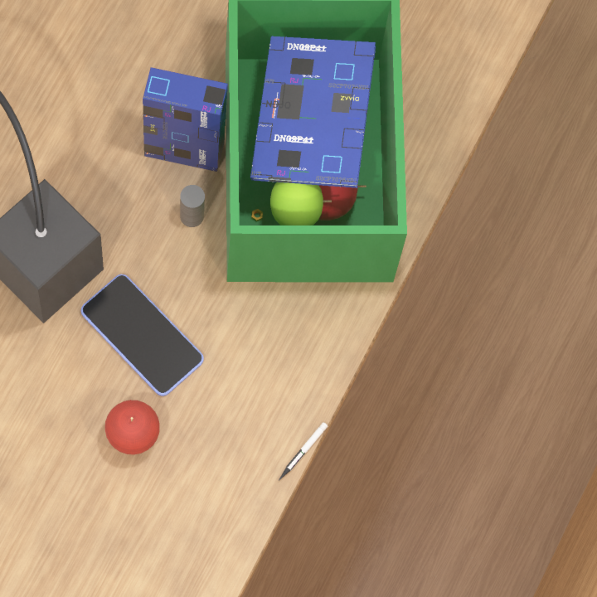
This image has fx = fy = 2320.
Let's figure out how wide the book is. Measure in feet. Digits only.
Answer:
0.4
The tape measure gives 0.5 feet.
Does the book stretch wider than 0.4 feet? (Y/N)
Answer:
Y
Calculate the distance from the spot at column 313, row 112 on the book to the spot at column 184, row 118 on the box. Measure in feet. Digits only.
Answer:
0.6
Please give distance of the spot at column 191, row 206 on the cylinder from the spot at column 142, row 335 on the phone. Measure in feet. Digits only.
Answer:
0.7
